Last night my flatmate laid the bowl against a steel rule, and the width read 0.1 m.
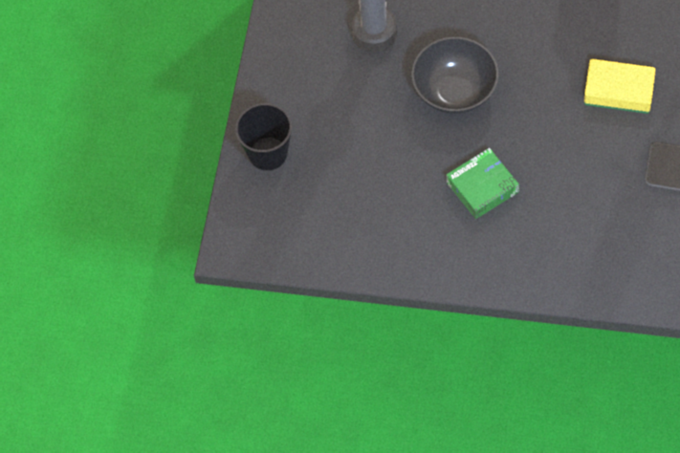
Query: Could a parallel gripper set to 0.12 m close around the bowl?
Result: Yes.
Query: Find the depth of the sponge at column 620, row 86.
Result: 2.32 m.
